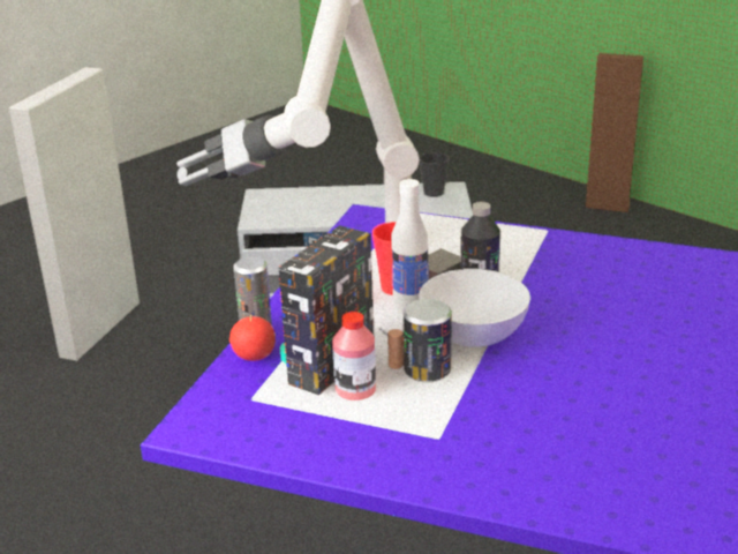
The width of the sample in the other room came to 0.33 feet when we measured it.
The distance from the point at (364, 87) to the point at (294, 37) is 11.7 feet.
